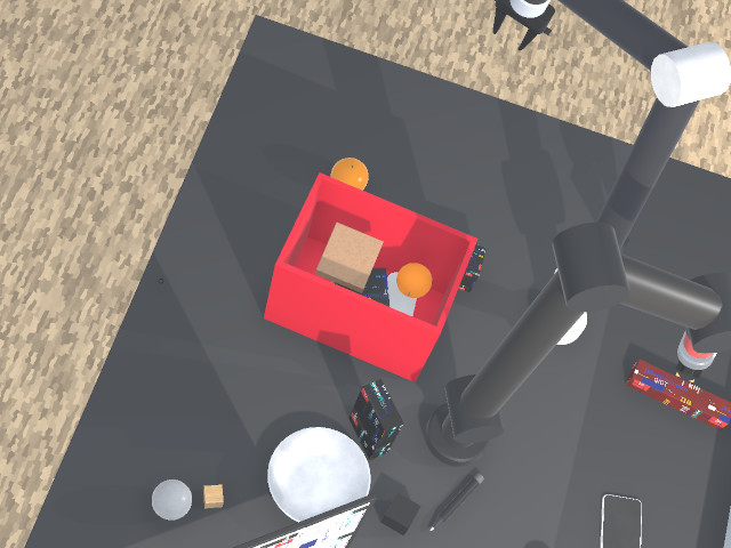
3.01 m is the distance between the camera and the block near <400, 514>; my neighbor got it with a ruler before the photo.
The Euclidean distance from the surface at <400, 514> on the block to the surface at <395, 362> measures 0.38 m.
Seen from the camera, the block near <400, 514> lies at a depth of 3.01 m.
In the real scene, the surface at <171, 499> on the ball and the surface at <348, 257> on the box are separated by 0.69 m, point to point.
